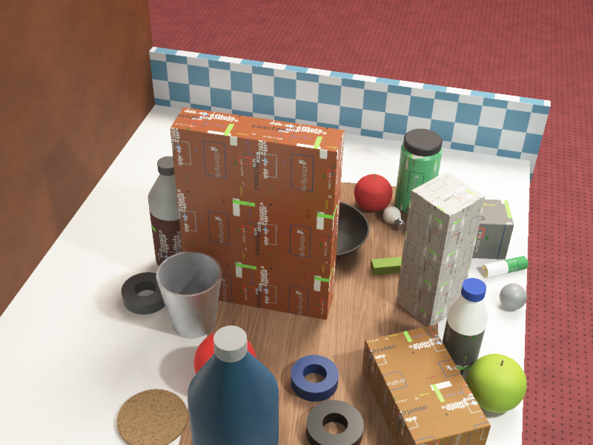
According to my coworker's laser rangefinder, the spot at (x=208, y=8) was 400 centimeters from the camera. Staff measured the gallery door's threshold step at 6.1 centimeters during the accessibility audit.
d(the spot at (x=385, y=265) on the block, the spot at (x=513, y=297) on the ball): 19.7 centimeters
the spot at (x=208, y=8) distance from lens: 400 centimeters
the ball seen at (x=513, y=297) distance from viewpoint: 116.2 centimeters
